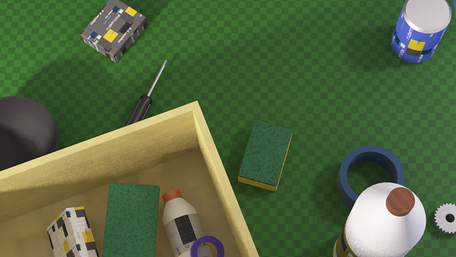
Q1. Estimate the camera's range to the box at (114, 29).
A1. It's about 1.234 m away.

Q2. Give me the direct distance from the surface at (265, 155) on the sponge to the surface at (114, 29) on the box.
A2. They're about 0.332 m apart.

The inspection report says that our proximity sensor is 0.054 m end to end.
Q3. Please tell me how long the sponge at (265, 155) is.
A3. I make the sponge at (265, 155) about 0.1 m.

